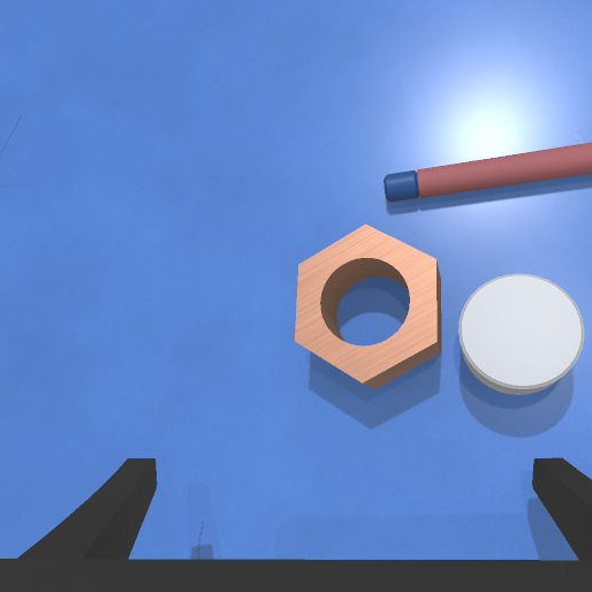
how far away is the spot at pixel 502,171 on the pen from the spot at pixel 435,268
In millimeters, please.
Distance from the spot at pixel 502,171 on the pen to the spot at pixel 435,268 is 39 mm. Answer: 39
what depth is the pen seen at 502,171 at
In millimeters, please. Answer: 168
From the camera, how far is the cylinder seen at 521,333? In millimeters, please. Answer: 144
